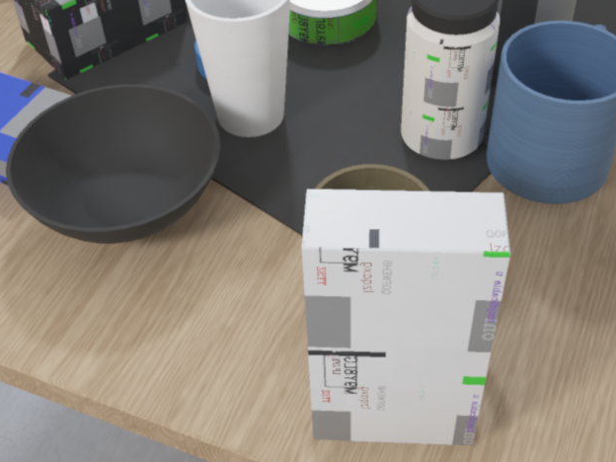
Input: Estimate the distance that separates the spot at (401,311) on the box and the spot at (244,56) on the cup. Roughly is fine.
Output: 0.27 m
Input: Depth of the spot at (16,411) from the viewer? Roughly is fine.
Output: 1.44 m
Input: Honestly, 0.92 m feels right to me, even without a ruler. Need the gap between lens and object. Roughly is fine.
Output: 1.44 m
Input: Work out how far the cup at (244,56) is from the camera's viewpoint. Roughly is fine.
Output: 0.63 m
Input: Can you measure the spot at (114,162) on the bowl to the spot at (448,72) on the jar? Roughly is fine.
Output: 0.25 m
